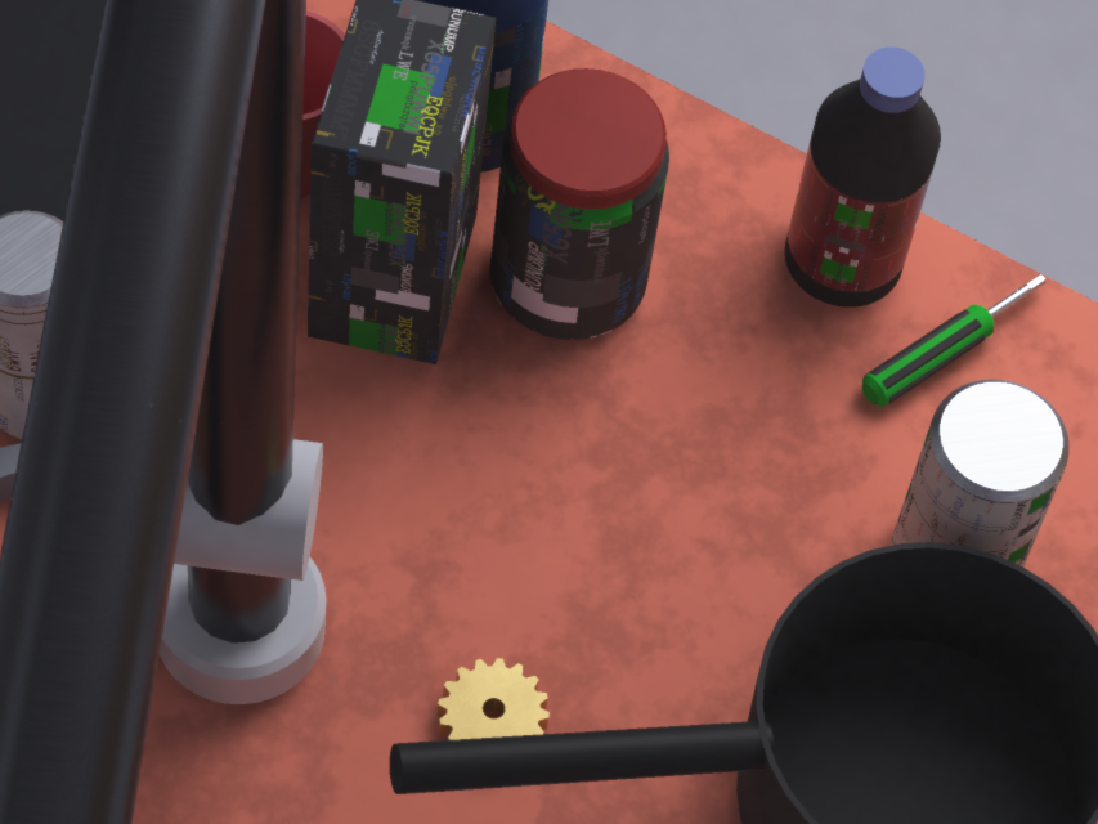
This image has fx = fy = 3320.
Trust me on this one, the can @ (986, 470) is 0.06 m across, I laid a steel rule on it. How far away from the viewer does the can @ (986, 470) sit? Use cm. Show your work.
True size ~ 6.0 cm (from the question)
Opposite edges: (920, 452), (1052, 496)
Size in pixels = sqrt((1052 - 920)**2 + (496 - 452)**2) = 139 px
Depth = focal length * true size / size in pixels = 3320 * 6.0 / 139 = 143.3 cm
